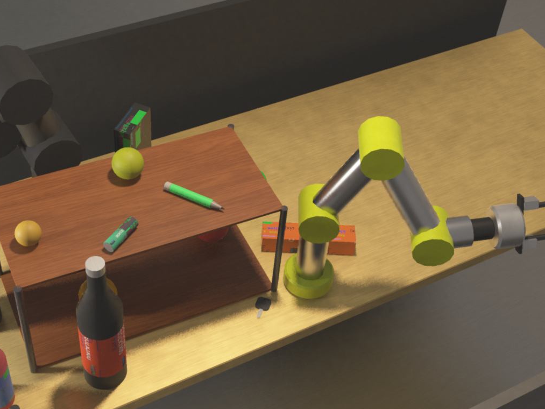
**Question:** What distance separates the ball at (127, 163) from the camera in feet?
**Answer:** 5.3ft

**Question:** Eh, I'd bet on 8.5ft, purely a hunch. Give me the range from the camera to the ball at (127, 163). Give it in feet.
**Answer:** 5.3ft

